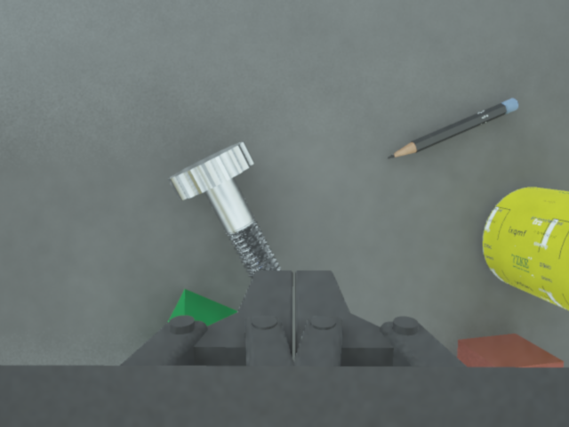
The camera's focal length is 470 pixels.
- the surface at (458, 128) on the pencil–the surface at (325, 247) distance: 4.7 inches
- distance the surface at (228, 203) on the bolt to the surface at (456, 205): 6.6 inches
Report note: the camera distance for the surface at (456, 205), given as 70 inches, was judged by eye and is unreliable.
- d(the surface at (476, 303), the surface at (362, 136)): 6.1 inches
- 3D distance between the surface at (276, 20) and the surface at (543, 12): 7.5 inches
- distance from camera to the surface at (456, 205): 13.1 inches
